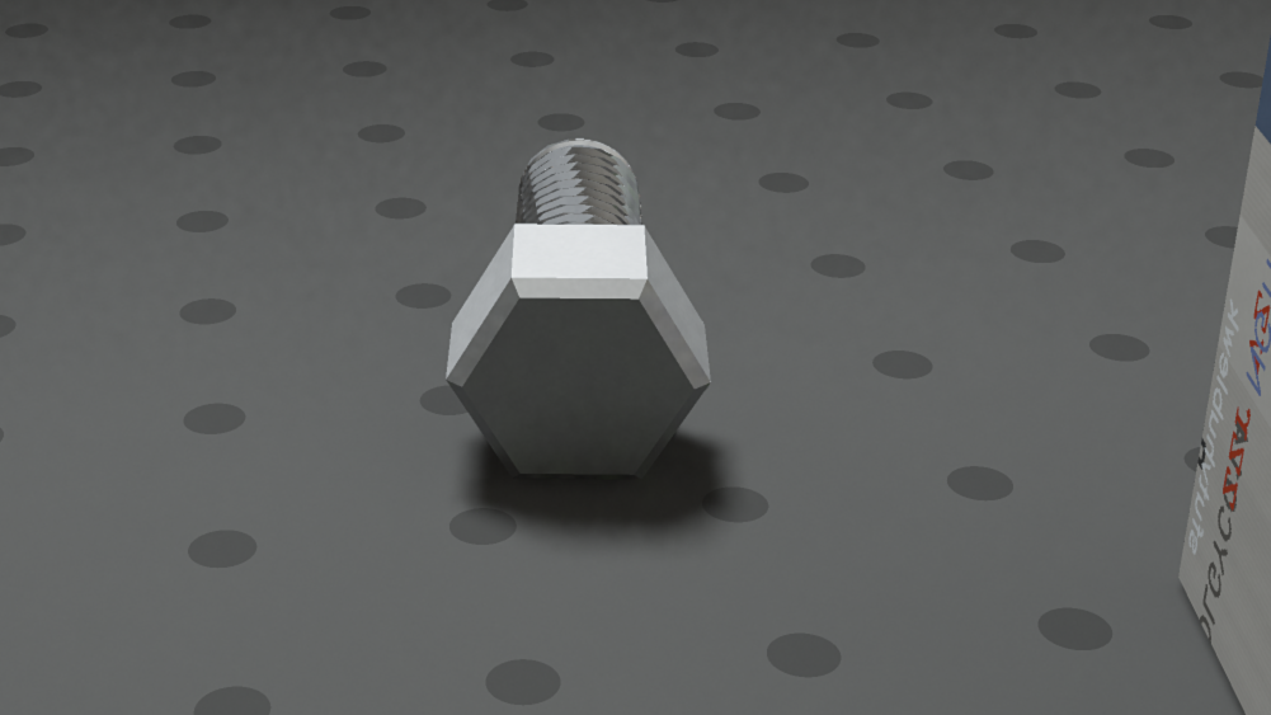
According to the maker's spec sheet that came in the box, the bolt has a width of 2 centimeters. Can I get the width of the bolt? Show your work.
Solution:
True span = 2.0 cm (as stated)
Answer: 2.0 cm
